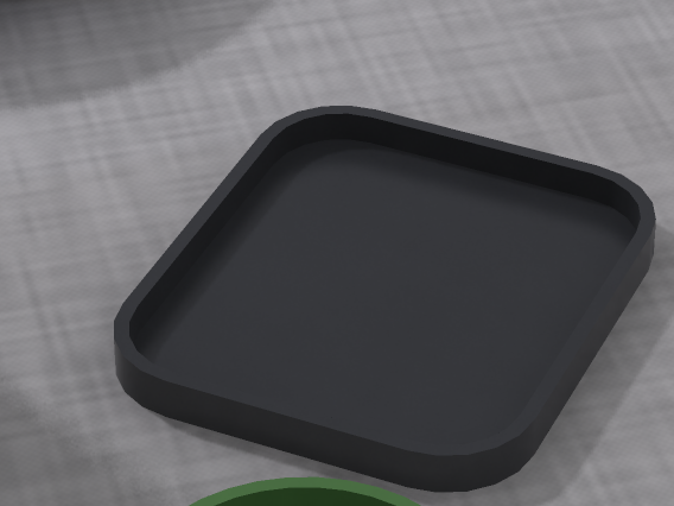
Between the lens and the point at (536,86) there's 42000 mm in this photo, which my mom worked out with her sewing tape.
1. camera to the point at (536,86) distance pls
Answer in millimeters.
Roughly 918 mm. The 42000 mm figure must have the wrong number or unit.
